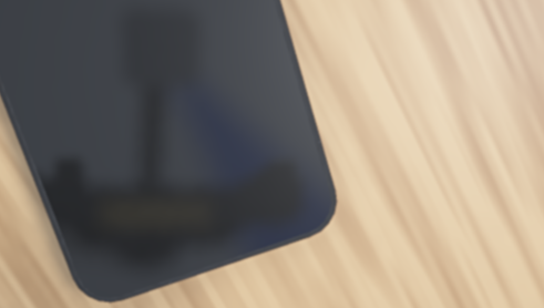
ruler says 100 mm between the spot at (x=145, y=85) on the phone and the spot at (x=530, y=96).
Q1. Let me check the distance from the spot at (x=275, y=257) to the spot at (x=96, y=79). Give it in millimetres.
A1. 65 mm

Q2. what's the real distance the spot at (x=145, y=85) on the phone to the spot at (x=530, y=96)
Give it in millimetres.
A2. 100 mm

